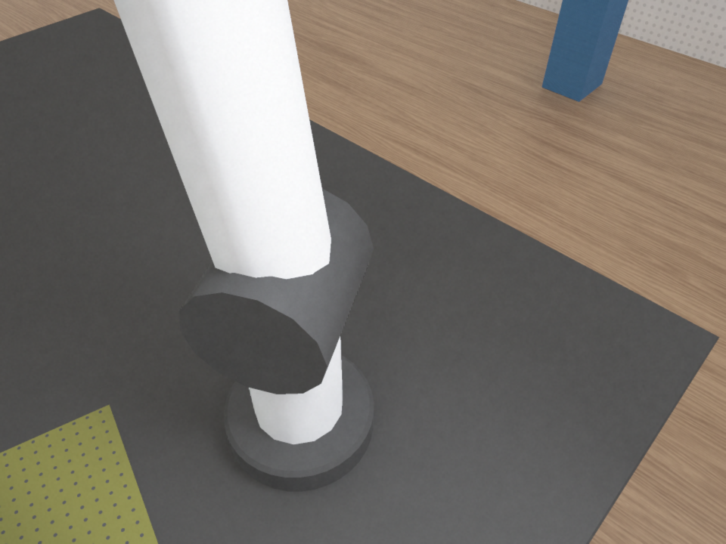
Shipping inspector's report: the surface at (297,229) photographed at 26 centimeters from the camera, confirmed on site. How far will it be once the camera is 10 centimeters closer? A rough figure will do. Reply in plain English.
Going by the figure you gave, it's 16 centimeters.

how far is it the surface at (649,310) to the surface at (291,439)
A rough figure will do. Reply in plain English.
I get 31 centimeters.

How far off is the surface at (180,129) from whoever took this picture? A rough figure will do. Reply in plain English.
It's 22 centimeters away.

